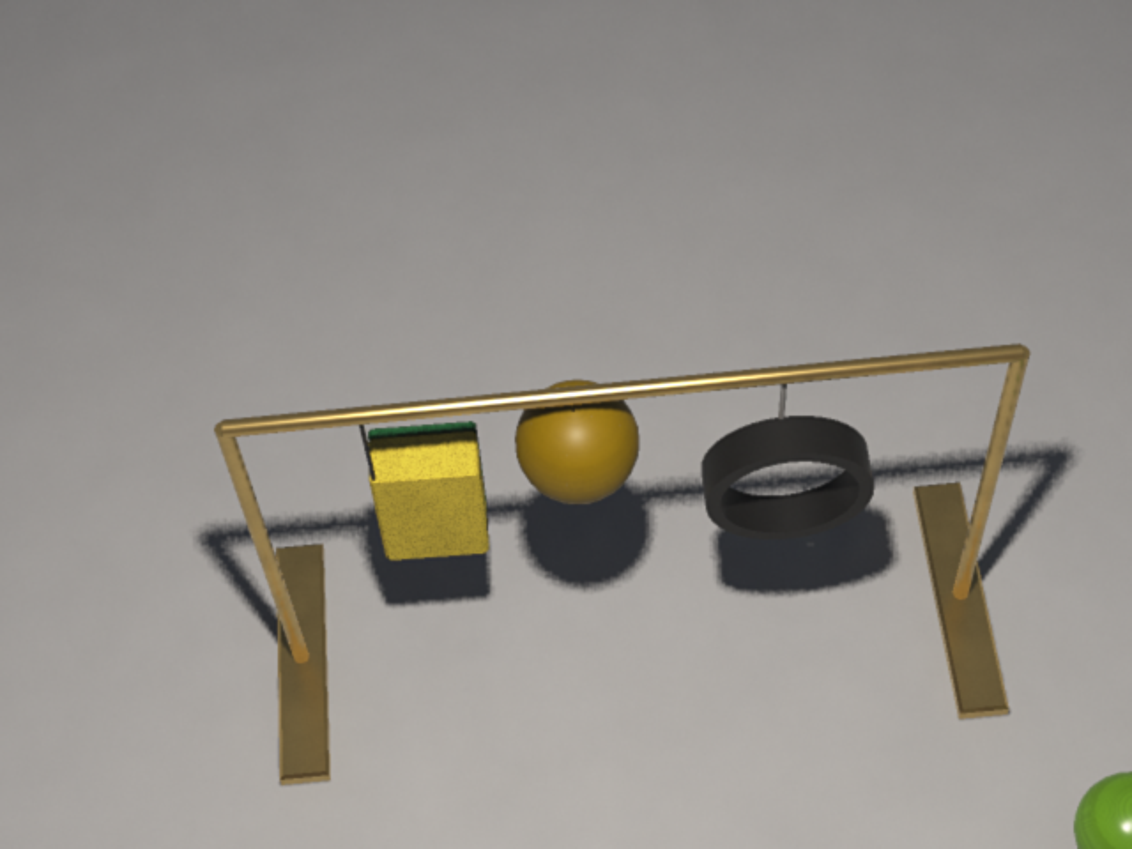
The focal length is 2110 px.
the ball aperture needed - 6 centimetres
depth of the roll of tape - 111 centimetres
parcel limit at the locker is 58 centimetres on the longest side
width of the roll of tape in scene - 9 centimetres
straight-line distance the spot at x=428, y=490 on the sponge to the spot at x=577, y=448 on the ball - 10 centimetres
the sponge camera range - 115 centimetres
